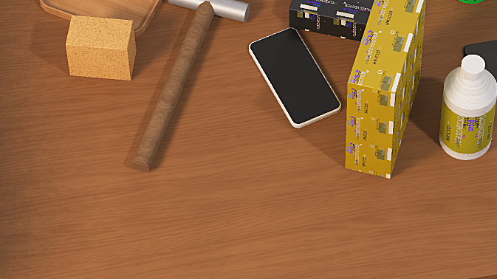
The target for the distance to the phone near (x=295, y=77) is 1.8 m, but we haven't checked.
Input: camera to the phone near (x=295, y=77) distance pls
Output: 2.97 m.
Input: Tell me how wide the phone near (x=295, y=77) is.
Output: 0.07 m.
